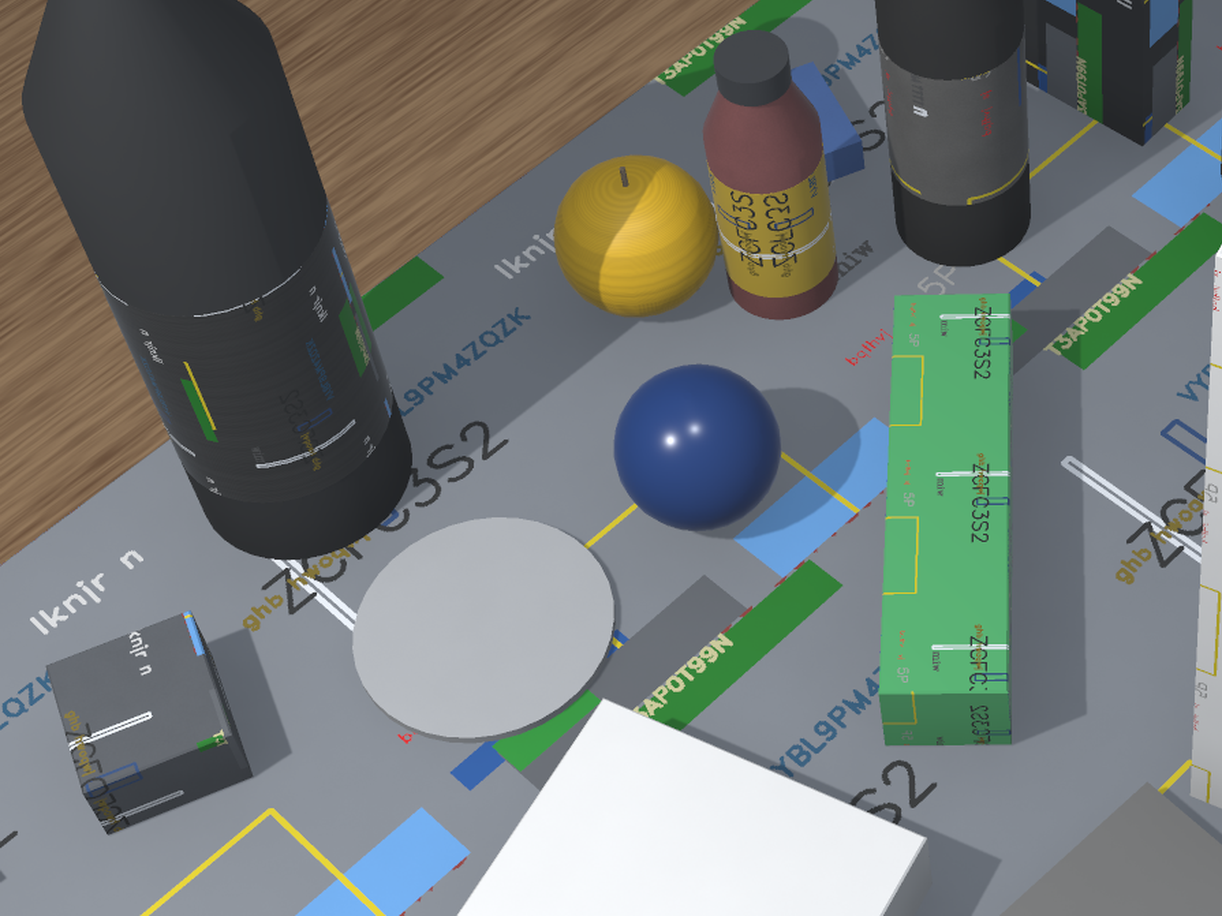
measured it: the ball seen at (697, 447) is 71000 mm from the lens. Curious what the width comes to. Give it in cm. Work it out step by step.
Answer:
71000 mm can't be right, so I'll go by the picture.
Depth: about 105.1 cm
Edge pixels: (613, 447), (780, 447)
Size in the image = 780 - 613 = 167 px
Focal length: about 2680 px
True size = depth * size in the image / focal length = 105.1 * 167 / 2680 = 6.5 cm
